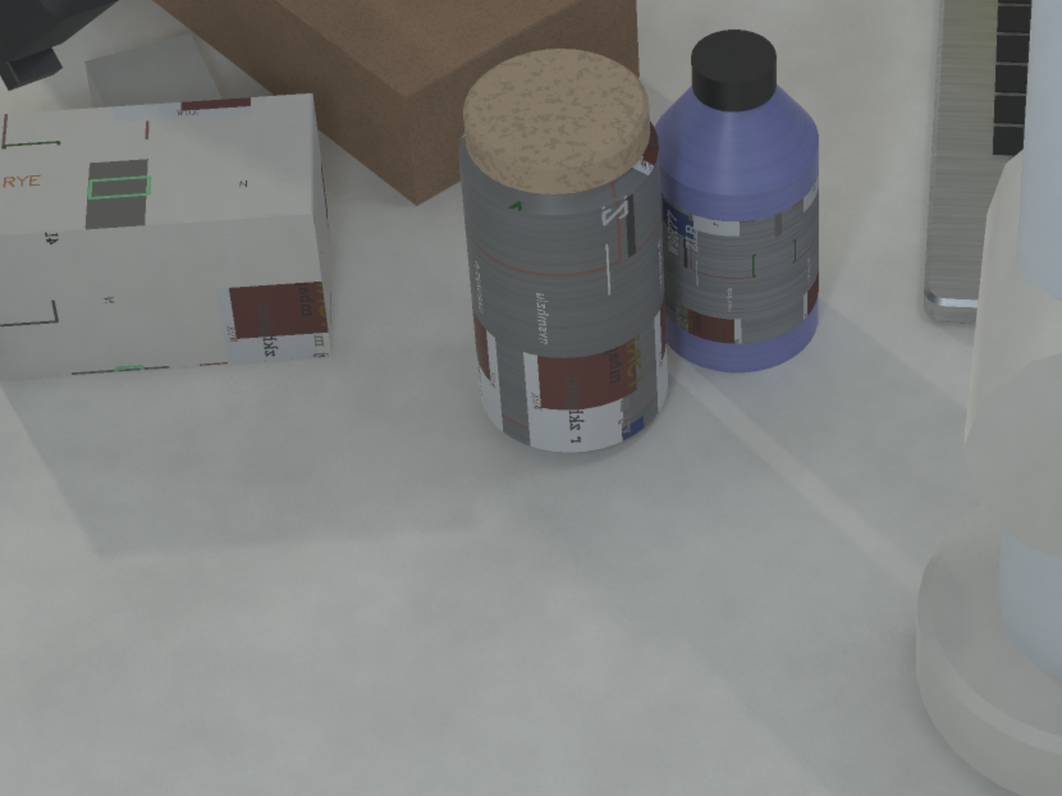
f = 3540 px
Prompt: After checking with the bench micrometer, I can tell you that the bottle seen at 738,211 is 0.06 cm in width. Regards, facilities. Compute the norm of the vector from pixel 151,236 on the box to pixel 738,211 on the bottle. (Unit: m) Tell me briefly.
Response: roughly 0.21 m

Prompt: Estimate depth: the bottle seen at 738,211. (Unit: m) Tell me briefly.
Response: About 1.25 m from the camera.

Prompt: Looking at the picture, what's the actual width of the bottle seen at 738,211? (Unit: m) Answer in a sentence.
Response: Roughly 0.06 m. The 0.06 cm figure must have the wrong number or unit.

